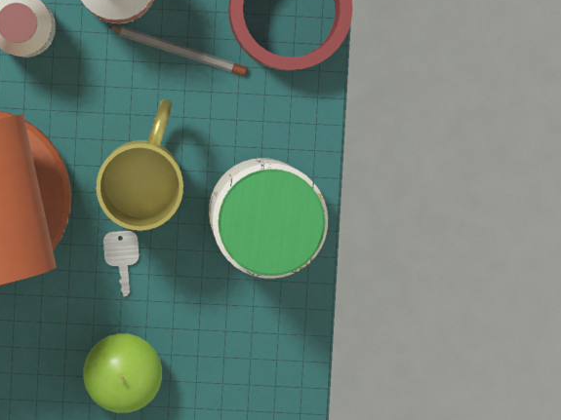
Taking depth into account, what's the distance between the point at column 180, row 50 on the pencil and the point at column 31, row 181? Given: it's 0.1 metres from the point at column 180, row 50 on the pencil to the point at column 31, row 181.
0.1 metres.
